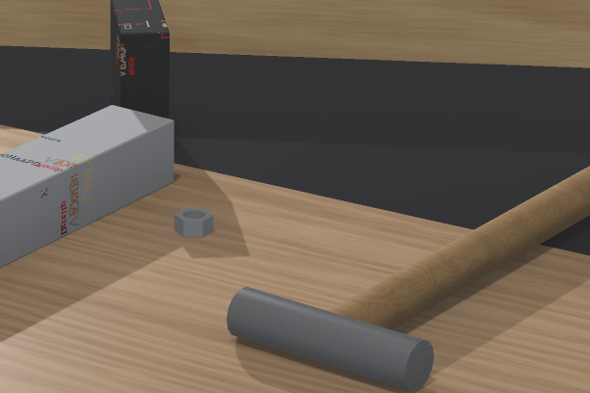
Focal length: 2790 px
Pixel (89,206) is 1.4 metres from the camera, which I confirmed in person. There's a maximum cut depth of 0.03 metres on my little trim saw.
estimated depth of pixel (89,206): 1.4 metres.
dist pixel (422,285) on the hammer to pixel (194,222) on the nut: 0.15 metres.
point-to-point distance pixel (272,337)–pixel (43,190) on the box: 0.17 metres.
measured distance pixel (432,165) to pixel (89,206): 0.2 metres.
